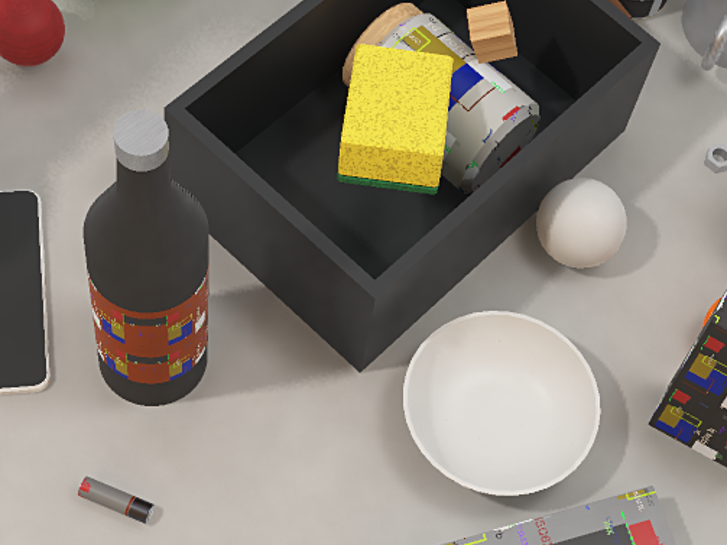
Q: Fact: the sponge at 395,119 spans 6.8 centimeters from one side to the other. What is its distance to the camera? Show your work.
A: Physical size = 6.8 cm, as given
Edge pixels: (346, 112), (446, 125)
Size in the image = √((446 - 346)² + (125 - 112)²) = 101 px
Focal length ≈ 1730 px
Depth = focal length × physical size / size in the image = 1730 × 6.8 / 101 = 116.5 cm
